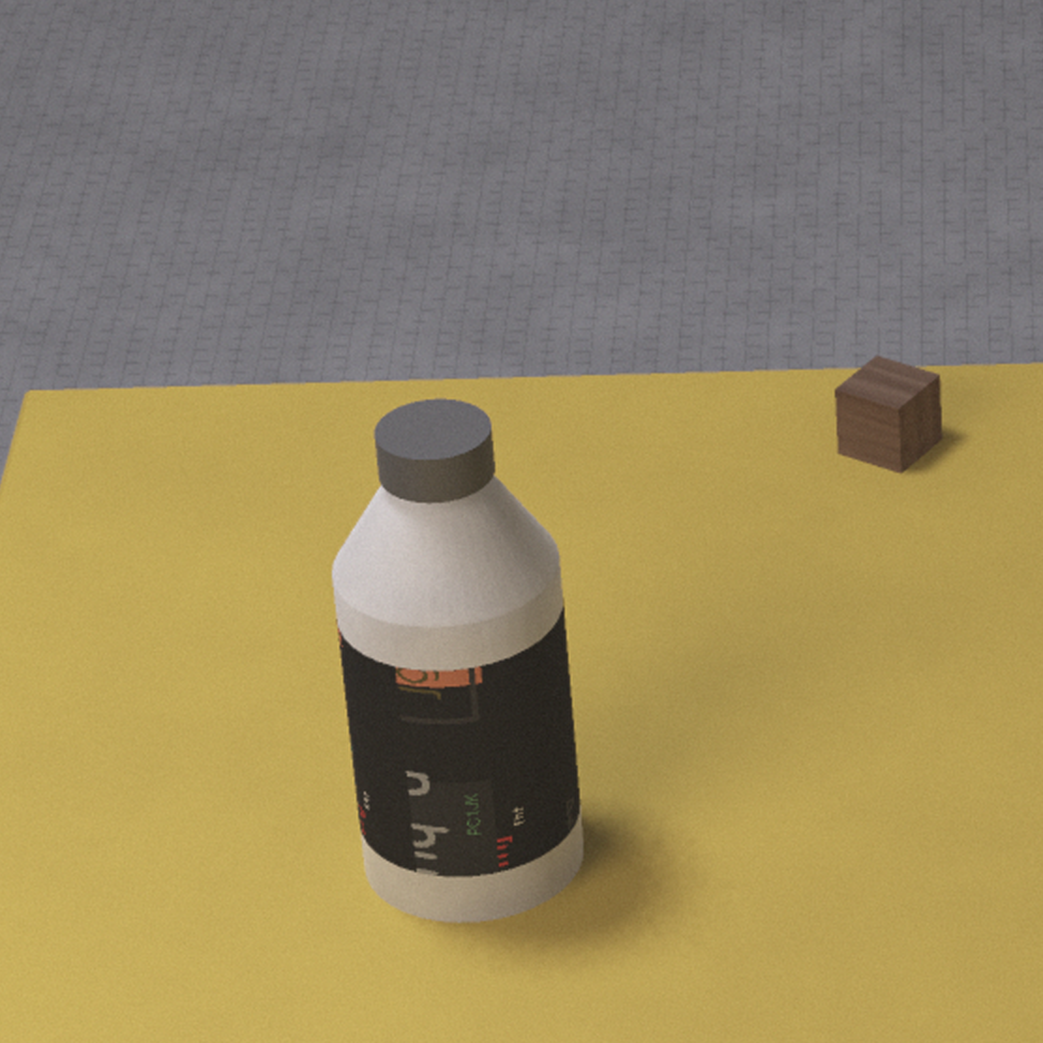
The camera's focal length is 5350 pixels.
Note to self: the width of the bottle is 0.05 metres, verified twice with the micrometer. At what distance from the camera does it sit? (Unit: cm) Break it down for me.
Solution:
Actual size = 5.0 cm, as given
Edges: (343, 671), (567, 649)
Size in pixels = sqrt((567 - 343)^2 + (671 - 649)^2) = 225 px
Distance = focal length * actual size / size in pixels = 5350 * 5.0 / 225 = 118.9 cm
